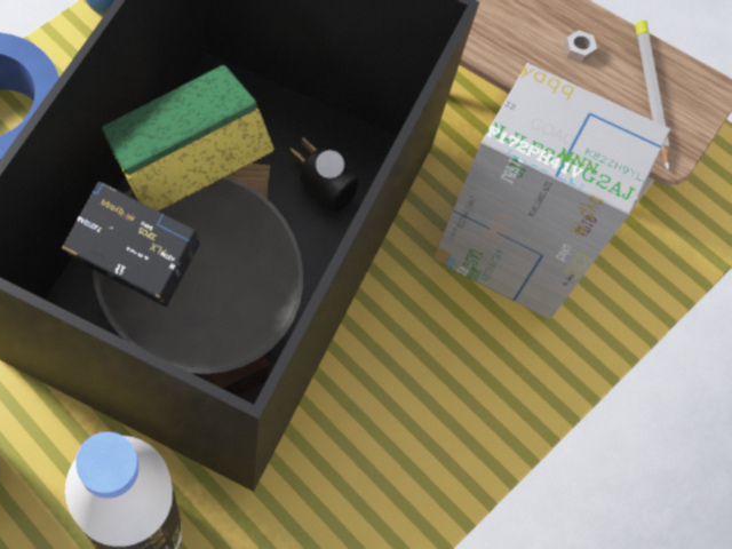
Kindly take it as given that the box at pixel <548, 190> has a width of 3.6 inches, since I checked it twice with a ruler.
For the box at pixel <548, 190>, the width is 3.6 inches.
